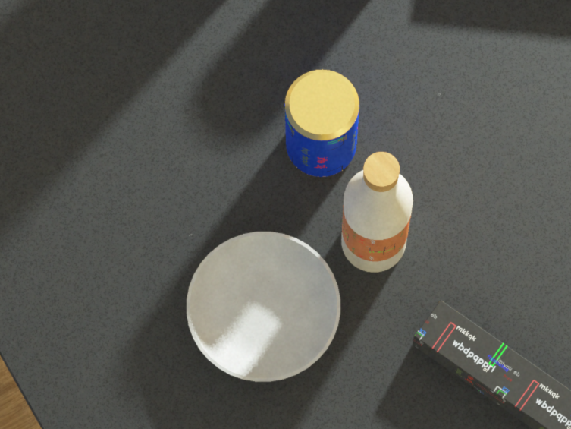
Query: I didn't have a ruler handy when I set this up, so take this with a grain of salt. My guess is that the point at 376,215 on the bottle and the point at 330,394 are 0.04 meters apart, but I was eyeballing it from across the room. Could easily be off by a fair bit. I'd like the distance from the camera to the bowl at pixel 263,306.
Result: About 2.11 meters
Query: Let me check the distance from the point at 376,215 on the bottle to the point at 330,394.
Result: About 0.21 meters
